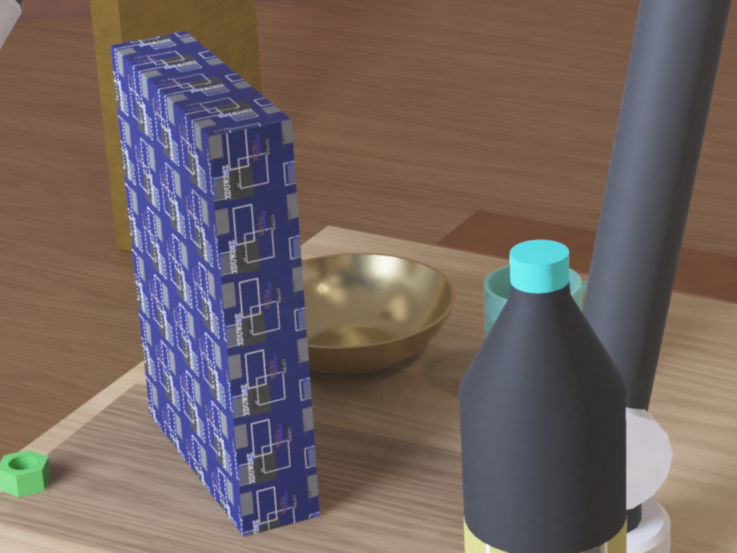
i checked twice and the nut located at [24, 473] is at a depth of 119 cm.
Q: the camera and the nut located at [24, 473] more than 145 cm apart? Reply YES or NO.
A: NO
